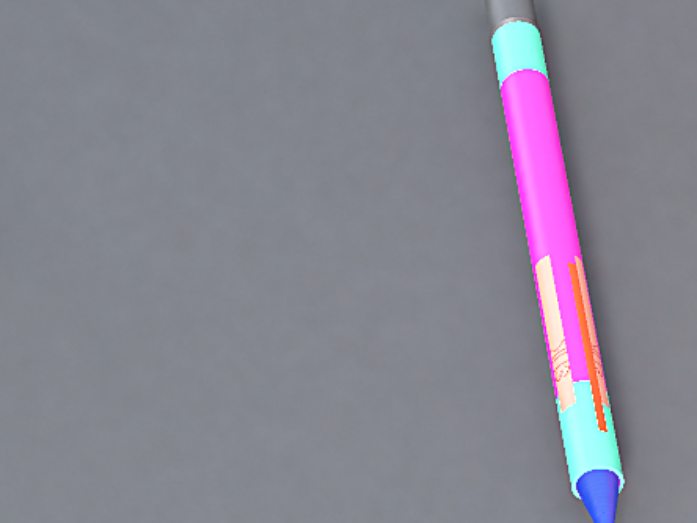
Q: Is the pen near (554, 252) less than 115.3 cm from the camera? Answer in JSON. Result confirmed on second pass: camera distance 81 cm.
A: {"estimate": true}
